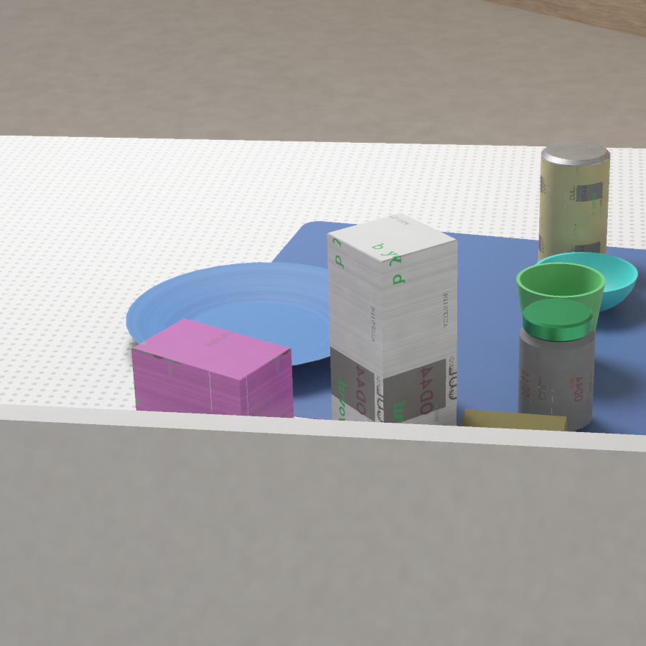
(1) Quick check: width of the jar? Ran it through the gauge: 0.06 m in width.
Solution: The physical width of the jar comes out to 0.06 m.
